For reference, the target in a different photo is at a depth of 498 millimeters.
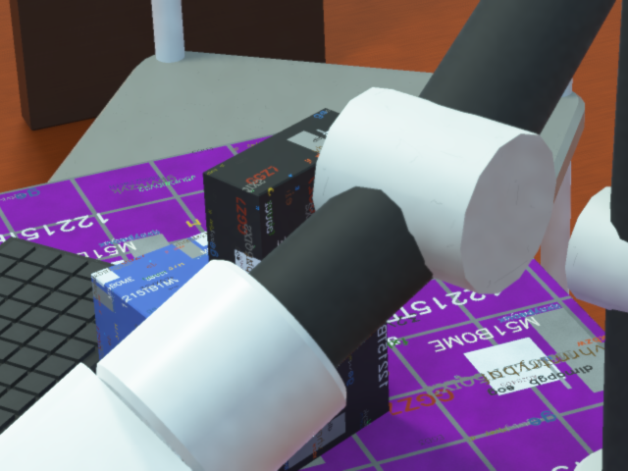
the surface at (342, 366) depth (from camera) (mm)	1305
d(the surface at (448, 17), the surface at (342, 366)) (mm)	2290
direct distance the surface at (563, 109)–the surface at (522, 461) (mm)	1015
